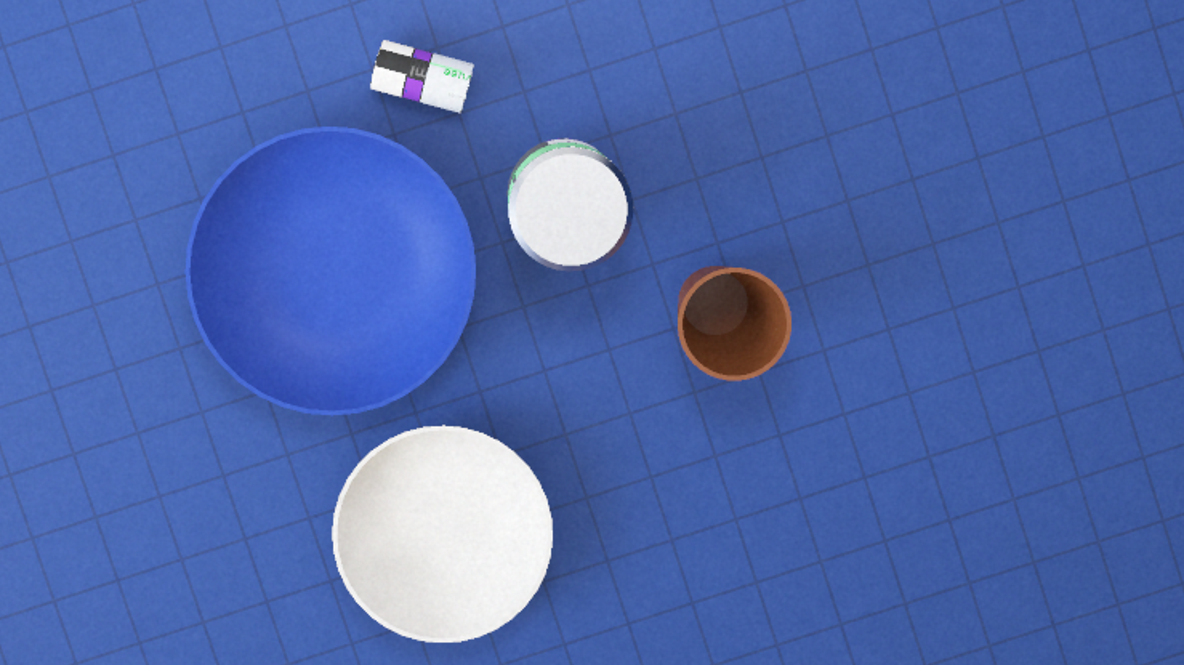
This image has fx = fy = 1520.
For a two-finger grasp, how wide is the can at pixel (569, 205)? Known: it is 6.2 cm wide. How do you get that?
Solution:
Physical size = 6.2 cm (your figure)
There's nothing to calculate: the width is 6.2 cm.
